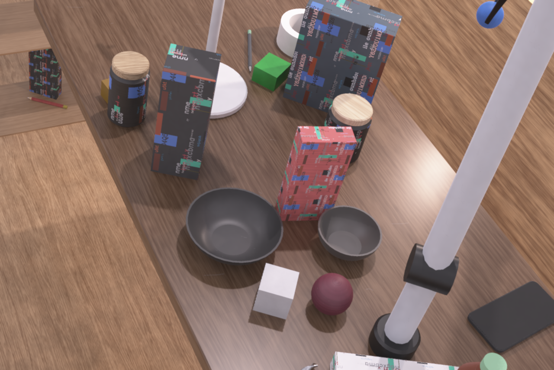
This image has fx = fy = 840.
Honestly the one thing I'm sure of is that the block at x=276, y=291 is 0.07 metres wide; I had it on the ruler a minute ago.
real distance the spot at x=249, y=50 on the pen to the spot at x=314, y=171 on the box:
0.62 metres
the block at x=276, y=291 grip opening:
0.07 metres
